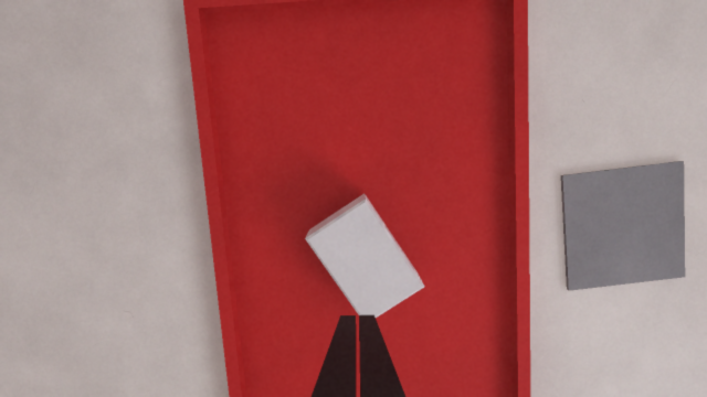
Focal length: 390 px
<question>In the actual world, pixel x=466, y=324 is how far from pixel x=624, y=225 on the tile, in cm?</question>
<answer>~10.6 cm.</answer>
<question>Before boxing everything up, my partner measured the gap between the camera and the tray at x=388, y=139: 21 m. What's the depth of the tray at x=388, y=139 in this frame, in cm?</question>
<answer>I think there's been a mix-up: it looks like 21.3 cm, not 21 m.</answer>
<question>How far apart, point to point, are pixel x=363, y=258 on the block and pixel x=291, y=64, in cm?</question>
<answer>~11 cm.</answer>
